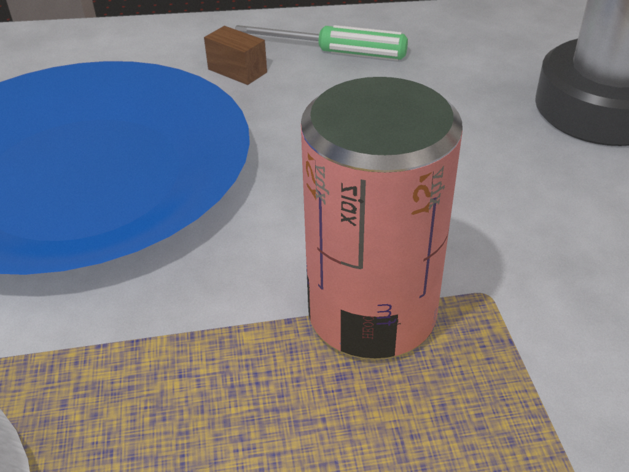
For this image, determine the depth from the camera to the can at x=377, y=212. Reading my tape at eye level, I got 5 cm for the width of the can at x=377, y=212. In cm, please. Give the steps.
Real span = 5.0 cm (as stated)
Edges: (304, 218), (450, 218)
Span in pixels = 450 - 304 = 146 px
Focal length ≈ 730 px
Distance from the camera = focal length * real span / span in pixels = 730 * 5.0 / 146 = 25.0 cm
